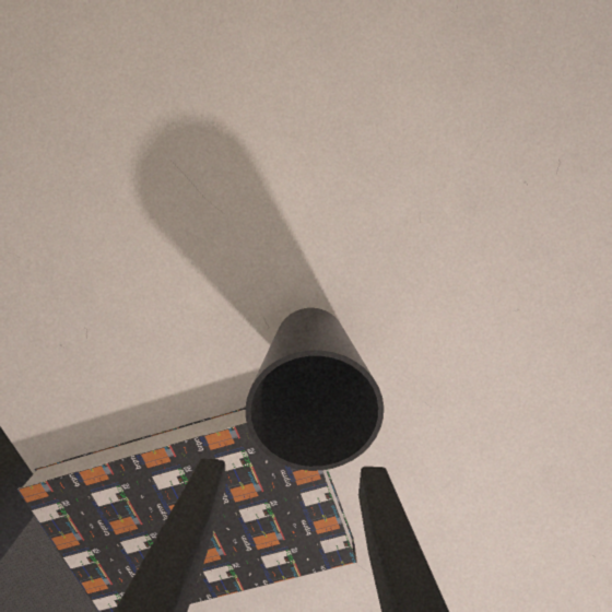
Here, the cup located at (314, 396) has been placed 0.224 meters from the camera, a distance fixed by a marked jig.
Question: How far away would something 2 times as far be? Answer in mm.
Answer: 448 millimetres

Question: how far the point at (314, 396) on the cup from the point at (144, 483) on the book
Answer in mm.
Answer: around 118 millimetres

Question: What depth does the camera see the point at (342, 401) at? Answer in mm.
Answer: around 211 millimetres

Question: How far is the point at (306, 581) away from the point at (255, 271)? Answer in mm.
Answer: around 227 millimetres

